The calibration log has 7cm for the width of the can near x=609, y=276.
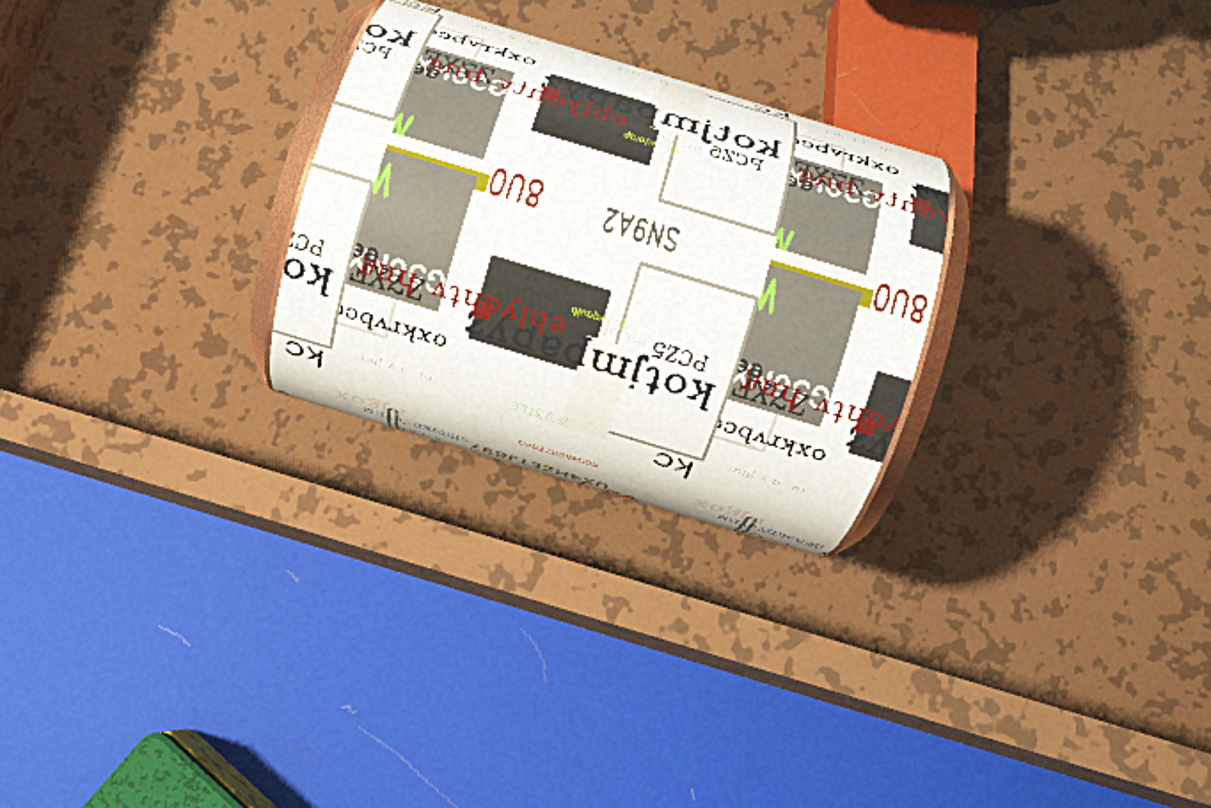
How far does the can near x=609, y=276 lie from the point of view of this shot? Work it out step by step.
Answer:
Real span = 7.0 cm (from the question)
Edge pixels: (550, 475), (669, 79)
Span in pixels = sqrt((669 - 550)**2 + (475 - 79)**2) = 413 px
Focal length ~ 1630 px
Distance = focal length * real span / span in pixels = 1630 * 7.0 / 413 = 27.6 cm
